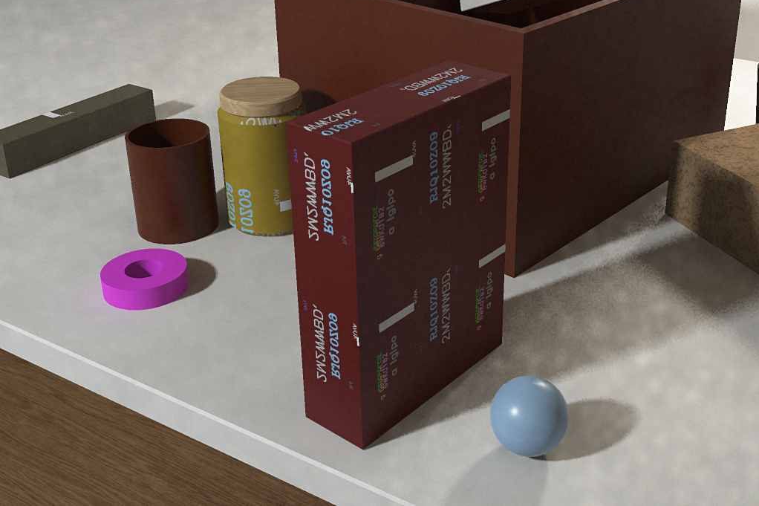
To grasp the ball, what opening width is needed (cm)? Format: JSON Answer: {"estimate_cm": 5}
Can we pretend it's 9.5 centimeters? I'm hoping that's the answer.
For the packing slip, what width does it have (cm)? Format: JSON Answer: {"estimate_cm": 5}
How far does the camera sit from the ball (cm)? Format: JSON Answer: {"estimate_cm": 60.9}
